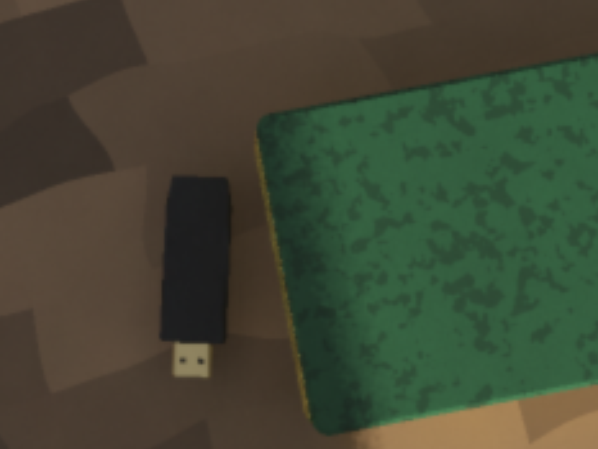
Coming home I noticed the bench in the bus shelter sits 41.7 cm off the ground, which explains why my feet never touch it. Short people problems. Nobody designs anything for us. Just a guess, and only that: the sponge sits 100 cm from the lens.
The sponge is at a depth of 30.8 cm.
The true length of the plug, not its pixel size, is 4 cm.
